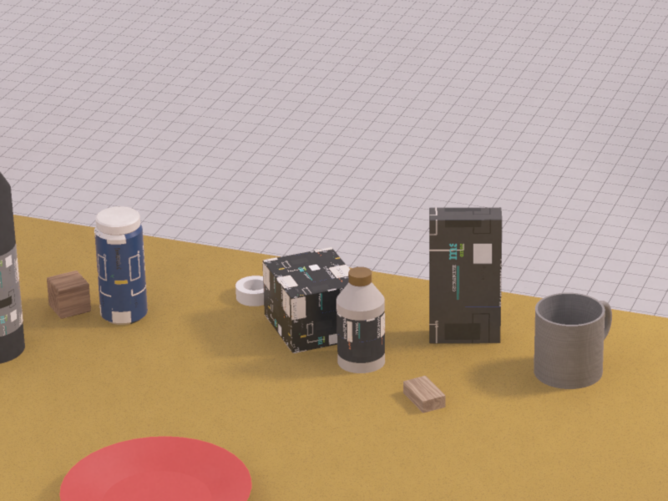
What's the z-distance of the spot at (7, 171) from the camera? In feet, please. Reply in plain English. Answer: The spot at (7, 171) has a depth from the camera of 18ft.
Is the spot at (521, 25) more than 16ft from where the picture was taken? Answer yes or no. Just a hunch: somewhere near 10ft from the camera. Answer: yes
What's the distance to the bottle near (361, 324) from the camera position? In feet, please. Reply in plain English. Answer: The scene depth at the bottle near (361, 324) is 10ft.
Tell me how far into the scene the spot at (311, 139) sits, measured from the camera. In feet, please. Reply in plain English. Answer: The spot at (311, 139) has a depth from the camera of 18ft.
